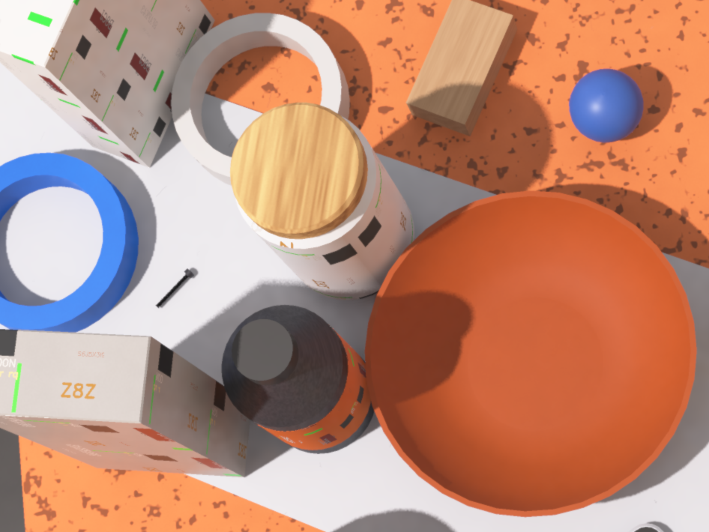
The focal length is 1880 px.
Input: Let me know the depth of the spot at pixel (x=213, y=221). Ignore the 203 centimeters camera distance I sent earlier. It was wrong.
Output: 106.1 centimeters
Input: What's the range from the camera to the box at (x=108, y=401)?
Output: 84.9 centimeters
